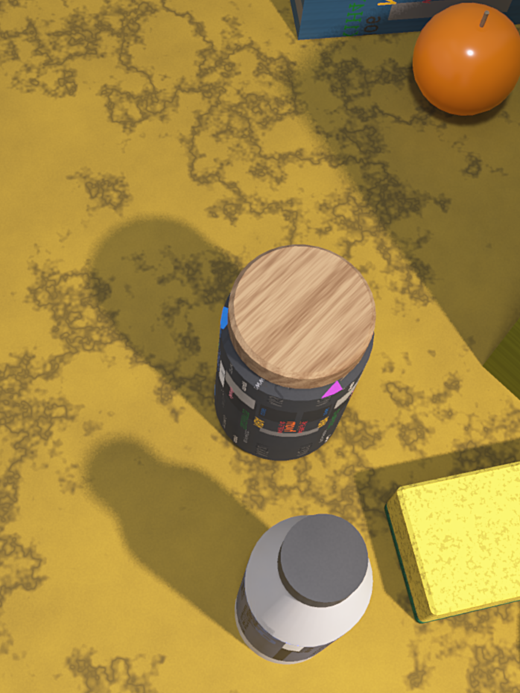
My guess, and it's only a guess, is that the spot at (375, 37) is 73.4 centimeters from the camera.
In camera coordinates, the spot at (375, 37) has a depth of 59 centimeters.
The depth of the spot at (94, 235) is 52.5 centimeters.
